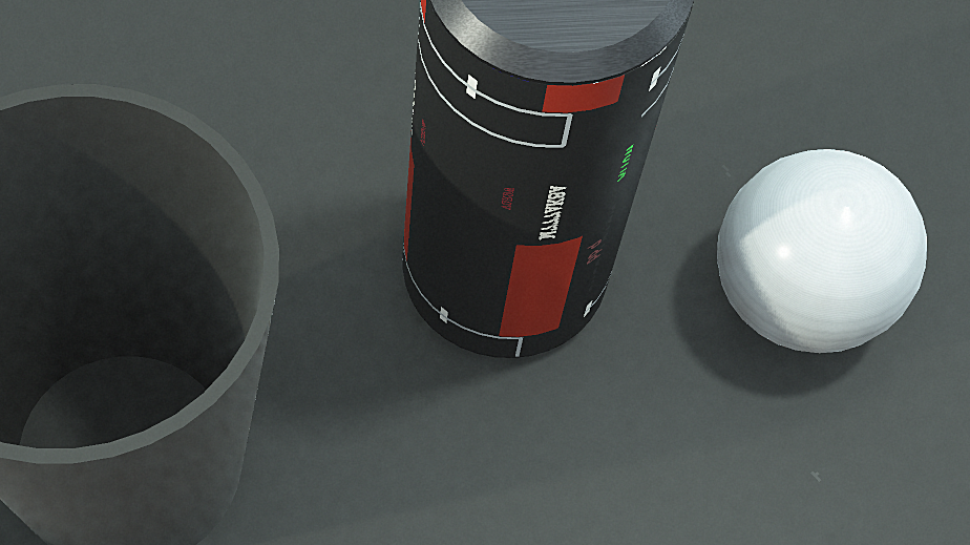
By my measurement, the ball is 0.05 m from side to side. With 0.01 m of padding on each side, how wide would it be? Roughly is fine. 0.07 m
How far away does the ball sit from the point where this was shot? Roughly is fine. ~0.44 m
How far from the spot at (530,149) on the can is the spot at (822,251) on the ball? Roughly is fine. ~0.1 m
